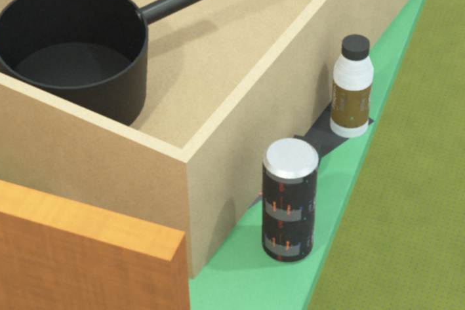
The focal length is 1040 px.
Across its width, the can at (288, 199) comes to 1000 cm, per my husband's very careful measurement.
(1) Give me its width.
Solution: That 1000 cm doesn't fit this picture. I'd estimate 5.1 cm.
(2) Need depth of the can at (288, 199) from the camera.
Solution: 99.2 cm or so.
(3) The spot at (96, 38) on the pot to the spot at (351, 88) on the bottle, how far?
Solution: I'd say 31.7 cm.
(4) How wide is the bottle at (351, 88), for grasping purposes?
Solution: 4.3 cm
